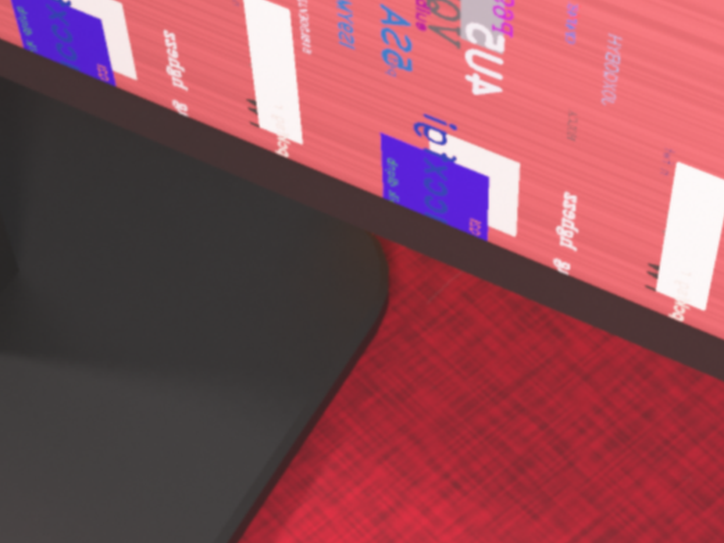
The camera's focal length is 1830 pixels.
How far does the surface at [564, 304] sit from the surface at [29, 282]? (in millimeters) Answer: 202 mm
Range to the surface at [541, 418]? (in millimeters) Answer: 428 mm
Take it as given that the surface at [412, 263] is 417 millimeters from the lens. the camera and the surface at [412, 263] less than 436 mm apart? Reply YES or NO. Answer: YES
